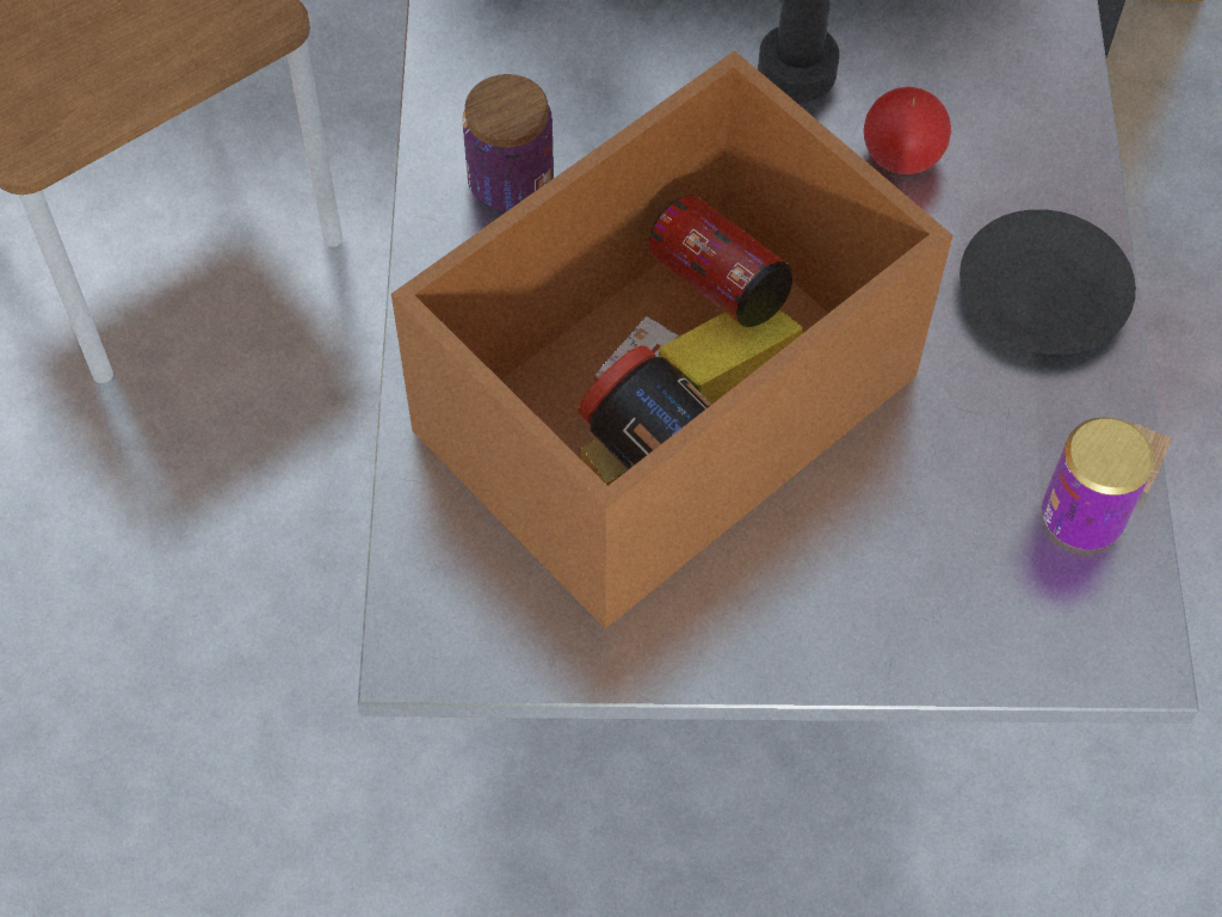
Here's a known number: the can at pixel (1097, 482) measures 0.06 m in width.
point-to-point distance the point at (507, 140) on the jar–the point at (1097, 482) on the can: 0.5 m
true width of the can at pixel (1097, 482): 0.06 m
